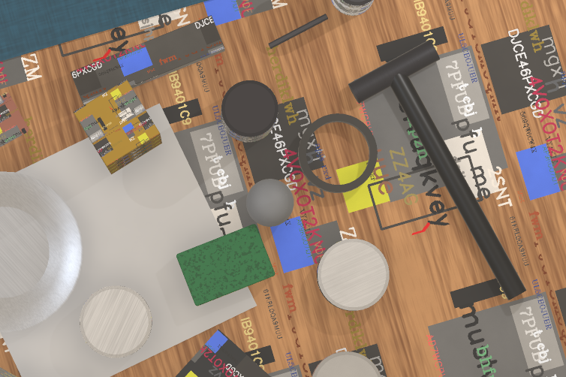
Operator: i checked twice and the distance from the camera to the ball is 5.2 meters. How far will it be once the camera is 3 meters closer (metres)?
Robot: 2.2 meters
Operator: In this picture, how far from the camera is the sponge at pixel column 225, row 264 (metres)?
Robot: 5.2 meters
